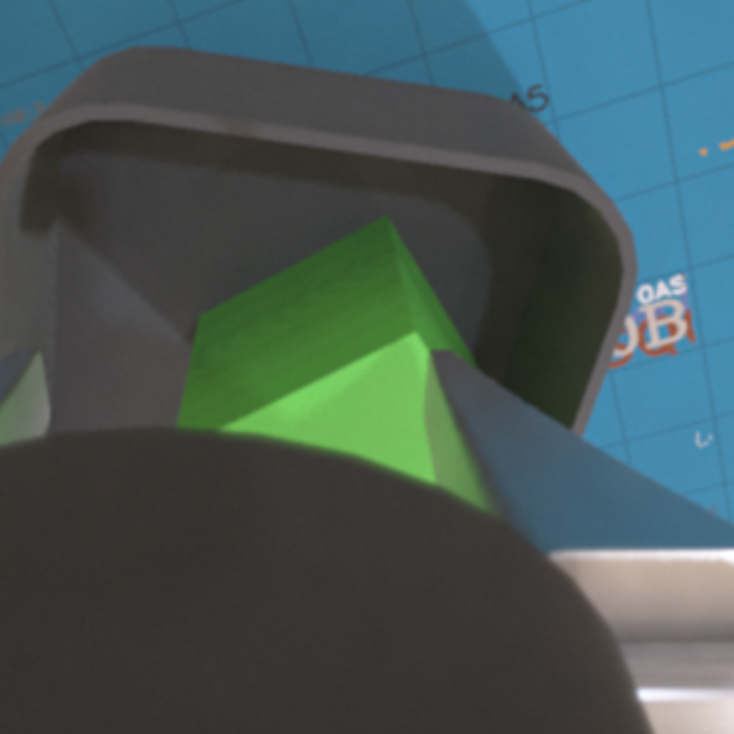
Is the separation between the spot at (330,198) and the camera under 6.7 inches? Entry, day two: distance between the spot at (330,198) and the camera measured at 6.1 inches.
yes
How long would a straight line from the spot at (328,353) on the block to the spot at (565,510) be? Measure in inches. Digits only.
2.4
